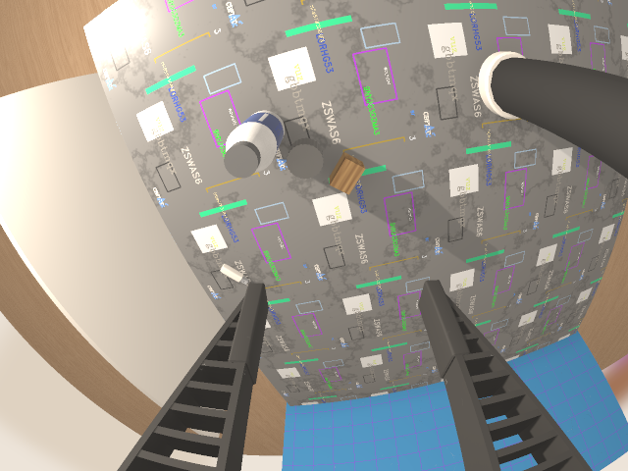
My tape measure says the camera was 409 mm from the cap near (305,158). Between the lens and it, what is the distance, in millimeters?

409

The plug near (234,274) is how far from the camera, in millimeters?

555

